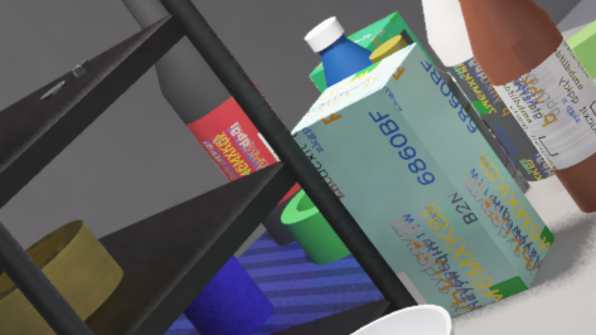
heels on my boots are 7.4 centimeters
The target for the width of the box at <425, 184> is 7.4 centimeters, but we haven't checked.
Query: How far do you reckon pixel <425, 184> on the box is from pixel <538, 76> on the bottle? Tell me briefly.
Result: Straight line: 11 centimeters.
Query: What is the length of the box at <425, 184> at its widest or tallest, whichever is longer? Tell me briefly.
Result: Somewhere around 18.7 centimeters.
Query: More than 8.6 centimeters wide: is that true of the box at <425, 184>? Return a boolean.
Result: True
